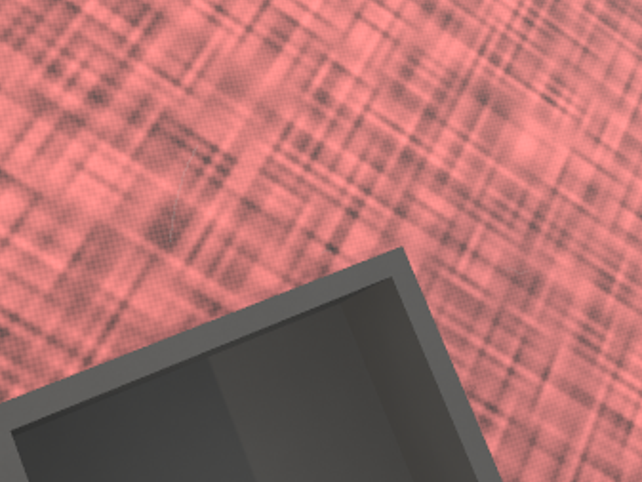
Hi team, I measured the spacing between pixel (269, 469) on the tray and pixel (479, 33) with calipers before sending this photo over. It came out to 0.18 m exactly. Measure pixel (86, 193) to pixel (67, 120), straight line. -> 0.024 m
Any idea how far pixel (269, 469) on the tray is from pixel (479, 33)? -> That's given as 0.18 m.
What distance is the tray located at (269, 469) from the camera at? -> The camera is 0.325 m from the tray located at (269, 469).
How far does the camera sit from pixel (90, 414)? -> 0.312 m from the camera.
